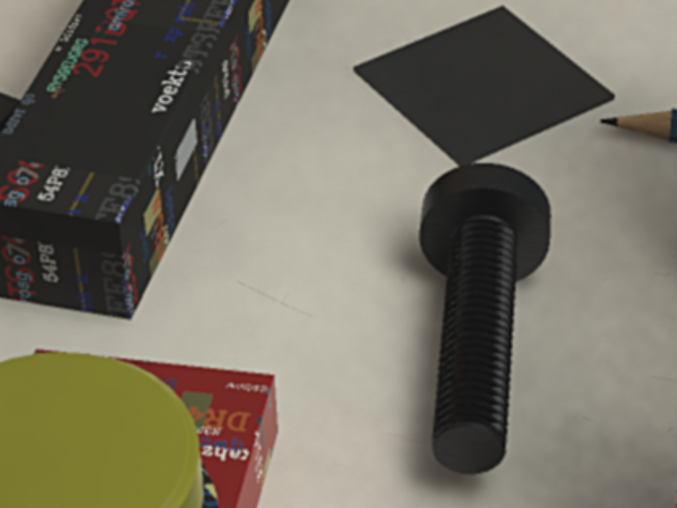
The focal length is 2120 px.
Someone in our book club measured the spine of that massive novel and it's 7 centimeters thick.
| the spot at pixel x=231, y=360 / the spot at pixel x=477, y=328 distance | 8 centimeters. |
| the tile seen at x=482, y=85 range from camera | 69 centimeters. |
